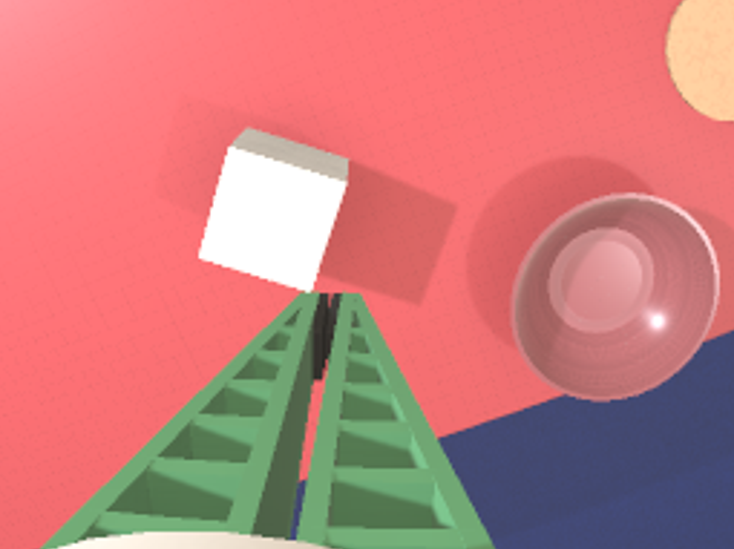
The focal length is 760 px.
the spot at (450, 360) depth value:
47.9 centimeters
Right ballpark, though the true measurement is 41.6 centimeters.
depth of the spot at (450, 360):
41.6 centimeters
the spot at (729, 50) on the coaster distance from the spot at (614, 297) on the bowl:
14.8 centimeters
